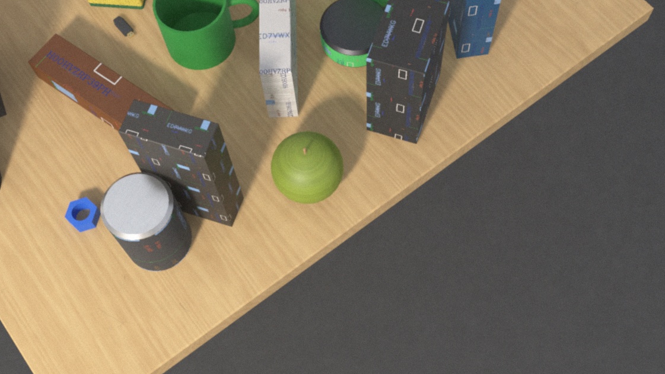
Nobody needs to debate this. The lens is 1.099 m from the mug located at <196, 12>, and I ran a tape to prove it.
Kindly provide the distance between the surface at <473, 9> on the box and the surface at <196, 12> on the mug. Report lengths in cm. ~35.3 cm.
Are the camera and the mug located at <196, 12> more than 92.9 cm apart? Yes.
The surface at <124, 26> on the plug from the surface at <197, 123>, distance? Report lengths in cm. ~32.3 cm.
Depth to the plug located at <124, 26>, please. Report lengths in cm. ~109.2 cm.
